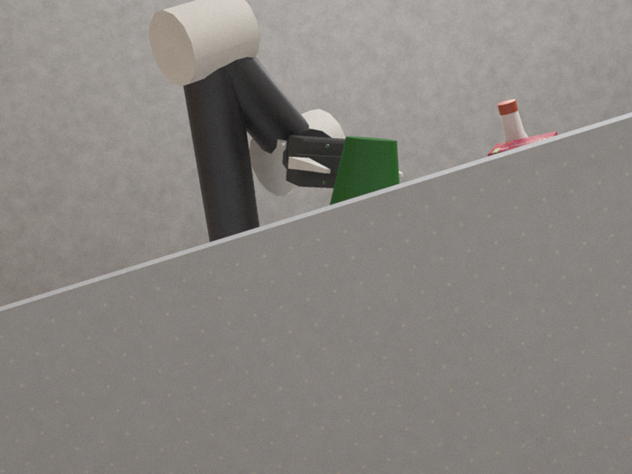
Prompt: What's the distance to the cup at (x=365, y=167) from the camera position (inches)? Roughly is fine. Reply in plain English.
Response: The cup at (x=365, y=167) sits 38 inches from the camera.

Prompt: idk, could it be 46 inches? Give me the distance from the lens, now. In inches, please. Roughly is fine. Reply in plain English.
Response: The distance between the lens and the cup at (x=365, y=167) is 38 inches.

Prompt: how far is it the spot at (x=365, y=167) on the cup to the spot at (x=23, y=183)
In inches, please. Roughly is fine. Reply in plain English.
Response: The vector from the spot at (x=365, y=167) on the cup to the spot at (x=23, y=183) has a length of 139 inches.

